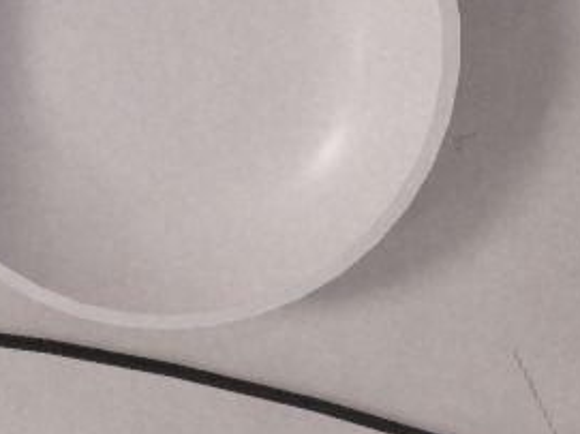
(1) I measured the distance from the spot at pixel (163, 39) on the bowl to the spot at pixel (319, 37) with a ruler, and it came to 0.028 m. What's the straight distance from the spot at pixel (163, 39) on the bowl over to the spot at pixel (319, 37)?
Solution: 0.028 m
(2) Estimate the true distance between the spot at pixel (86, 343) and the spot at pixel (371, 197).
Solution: roughly 0.069 m
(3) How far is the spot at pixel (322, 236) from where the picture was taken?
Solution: roughly 0.202 m
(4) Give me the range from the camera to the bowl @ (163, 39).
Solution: roughly 0.196 m
